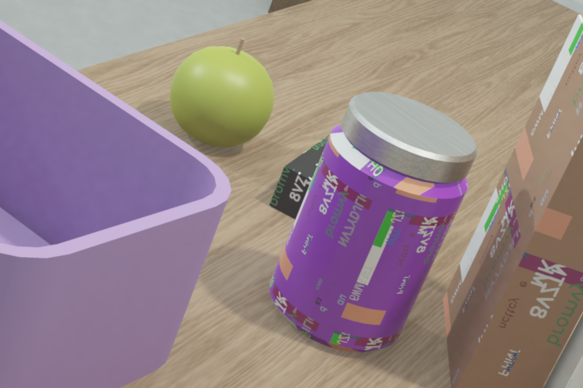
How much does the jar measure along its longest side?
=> About 12.7 centimeters, I think.
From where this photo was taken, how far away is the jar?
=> I'd say 61.6 centimeters.
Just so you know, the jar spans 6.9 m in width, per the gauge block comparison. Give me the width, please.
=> That 6.9 m doesn't fit this picture. I'd estimate 6.9 centimeters.
